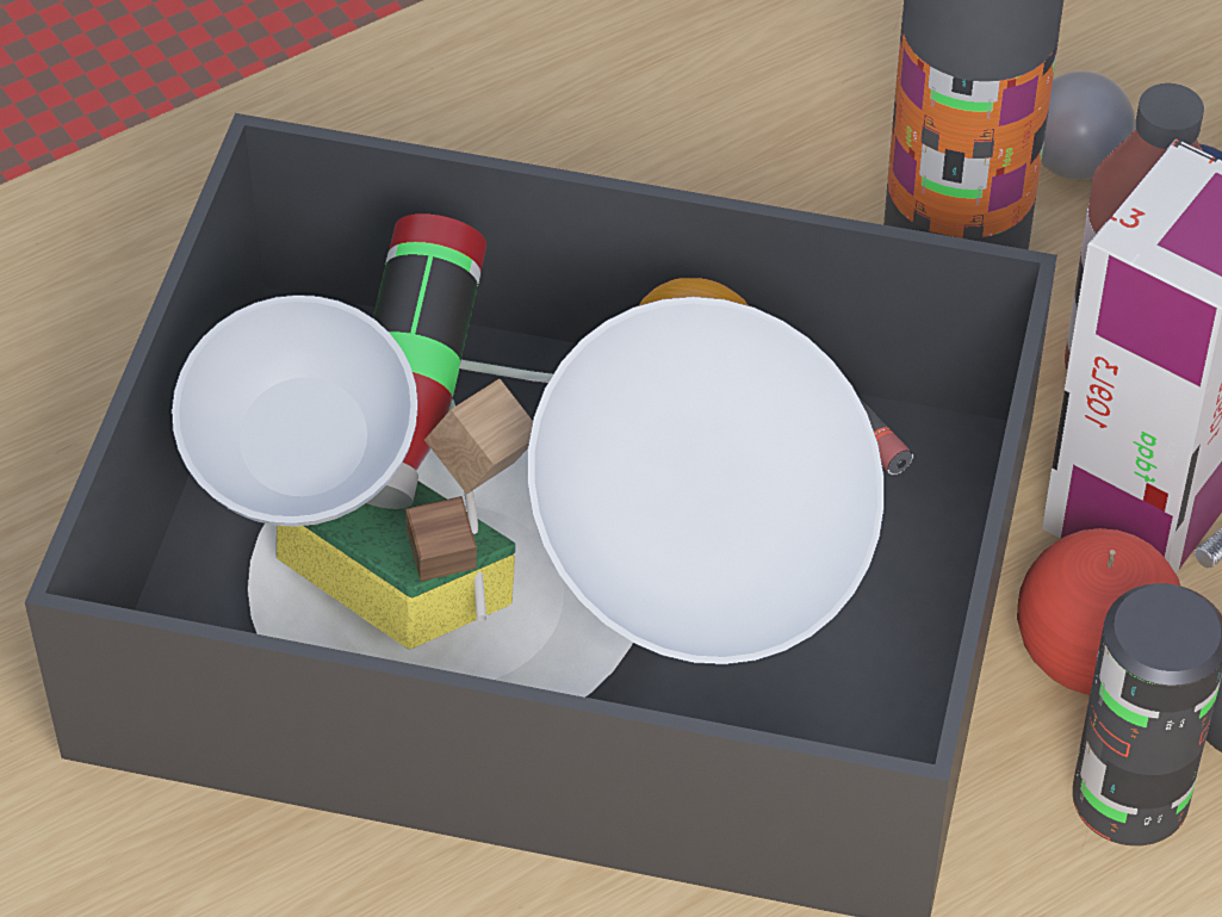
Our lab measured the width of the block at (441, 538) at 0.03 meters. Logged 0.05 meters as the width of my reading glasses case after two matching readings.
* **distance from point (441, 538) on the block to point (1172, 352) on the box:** 0.36 meters.
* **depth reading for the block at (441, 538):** 1.59 meters.
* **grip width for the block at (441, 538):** 0.03 meters.
